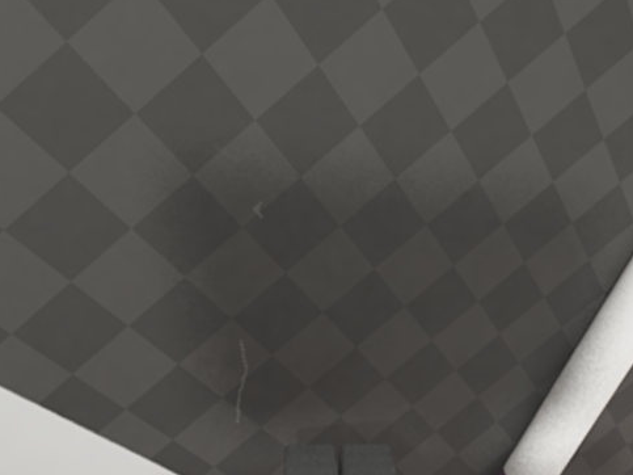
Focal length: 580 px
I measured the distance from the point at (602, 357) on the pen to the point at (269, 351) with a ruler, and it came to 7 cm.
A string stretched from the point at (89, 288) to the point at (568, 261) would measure 9 cm.
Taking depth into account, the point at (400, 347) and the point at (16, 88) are 8 cm apart.
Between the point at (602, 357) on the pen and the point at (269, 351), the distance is 7 cm.
